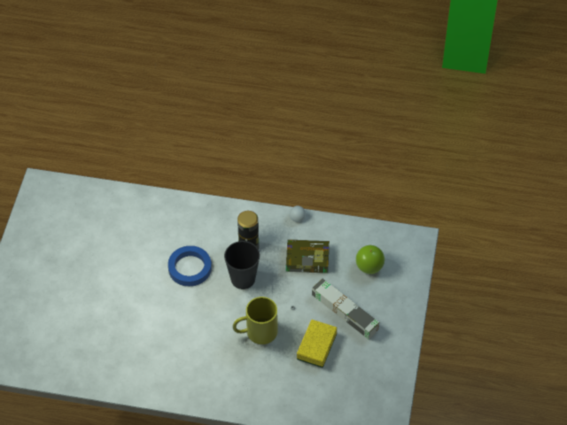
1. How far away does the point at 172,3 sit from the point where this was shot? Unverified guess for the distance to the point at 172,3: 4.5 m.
5.36 m.
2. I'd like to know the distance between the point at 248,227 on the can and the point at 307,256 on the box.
0.18 m.
